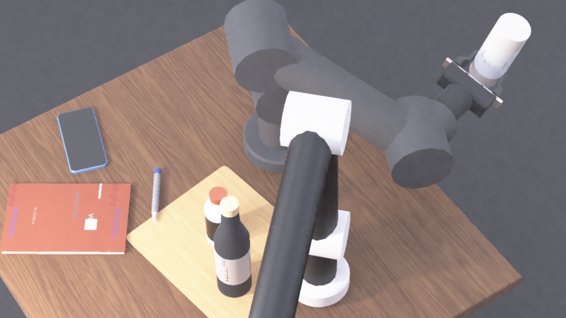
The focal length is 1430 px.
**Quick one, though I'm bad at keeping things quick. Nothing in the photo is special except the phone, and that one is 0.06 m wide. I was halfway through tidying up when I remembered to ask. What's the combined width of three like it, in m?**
0.18

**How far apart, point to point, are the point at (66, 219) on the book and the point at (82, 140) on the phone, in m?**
0.16

